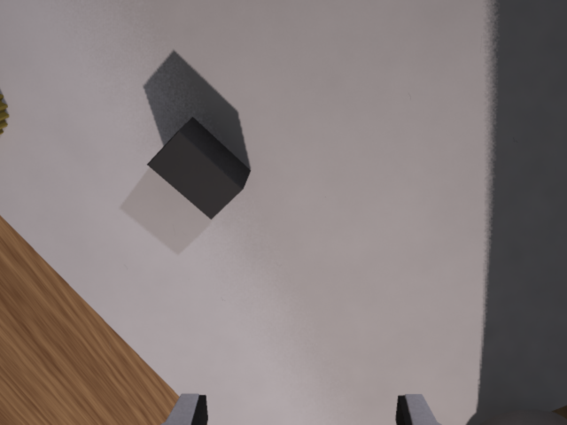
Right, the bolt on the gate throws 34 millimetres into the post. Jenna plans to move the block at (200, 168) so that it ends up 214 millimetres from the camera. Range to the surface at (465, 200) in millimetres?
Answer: 272 millimetres
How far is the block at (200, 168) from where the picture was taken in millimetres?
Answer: 246 millimetres
